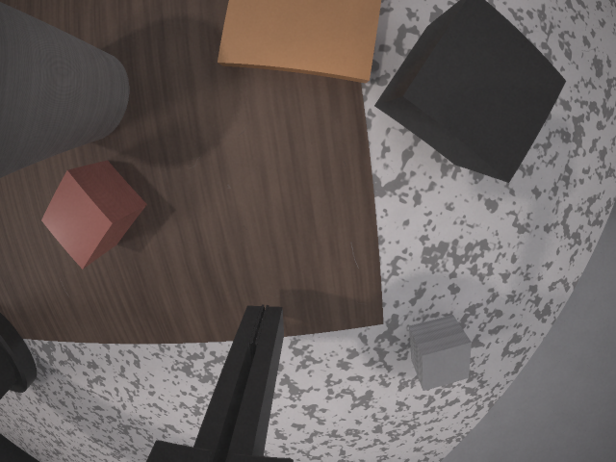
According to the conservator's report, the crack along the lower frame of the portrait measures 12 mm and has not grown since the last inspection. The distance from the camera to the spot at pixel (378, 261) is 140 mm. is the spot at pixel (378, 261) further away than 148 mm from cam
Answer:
No.
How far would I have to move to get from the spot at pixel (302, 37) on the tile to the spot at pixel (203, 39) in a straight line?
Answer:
About 42 mm.
